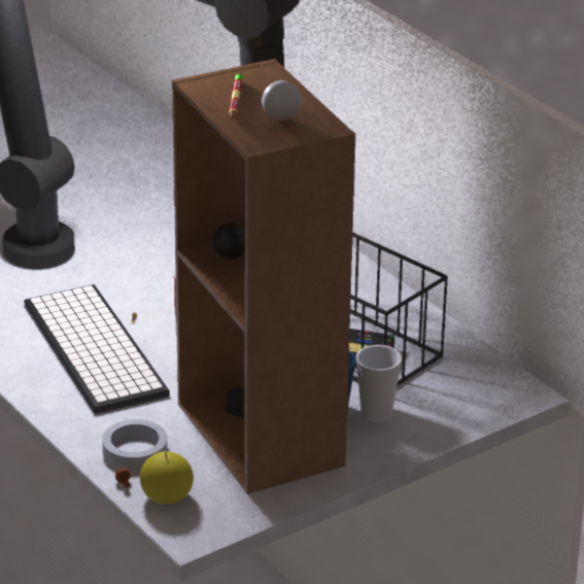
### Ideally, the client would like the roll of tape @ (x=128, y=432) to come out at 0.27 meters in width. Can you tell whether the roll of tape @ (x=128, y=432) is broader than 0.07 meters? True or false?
true

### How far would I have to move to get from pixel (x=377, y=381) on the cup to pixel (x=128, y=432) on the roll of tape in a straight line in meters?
0.4 meters

